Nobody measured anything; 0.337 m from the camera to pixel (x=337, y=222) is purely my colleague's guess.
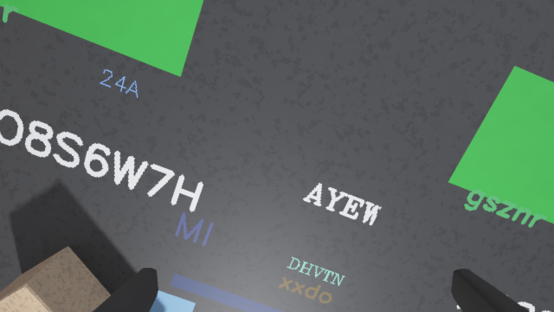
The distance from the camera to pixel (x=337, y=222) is 0.183 m.
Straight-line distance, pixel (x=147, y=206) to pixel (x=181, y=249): 0.029 m.
